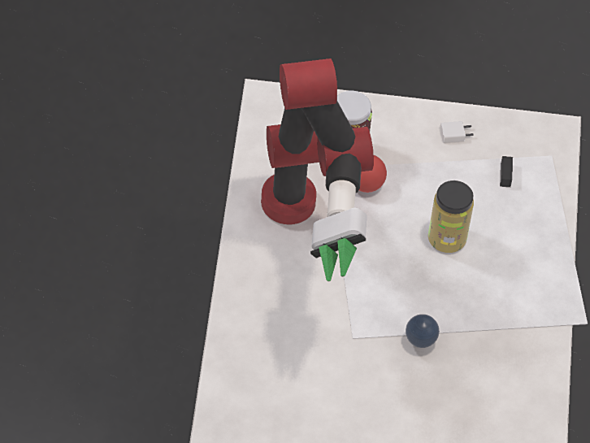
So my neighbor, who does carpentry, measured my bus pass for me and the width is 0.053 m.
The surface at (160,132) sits 4.9 m from the camera.
